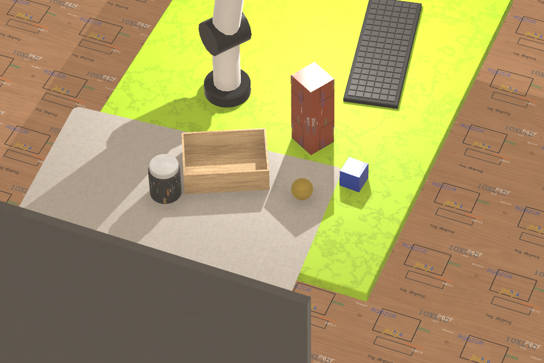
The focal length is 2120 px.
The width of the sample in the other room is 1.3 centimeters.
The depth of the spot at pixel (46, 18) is 619 centimeters.
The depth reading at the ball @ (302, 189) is 476 centimeters.
